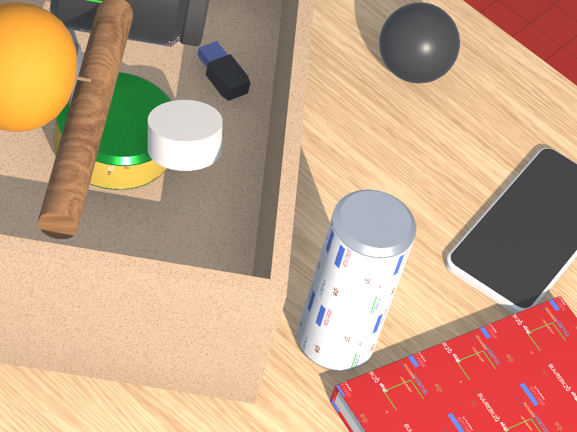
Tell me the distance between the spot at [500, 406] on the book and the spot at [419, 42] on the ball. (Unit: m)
about 0.29 meters
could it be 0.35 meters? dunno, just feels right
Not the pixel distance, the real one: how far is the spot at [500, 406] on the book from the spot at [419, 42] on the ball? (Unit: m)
about 0.29 meters
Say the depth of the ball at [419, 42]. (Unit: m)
about 1.48 meters
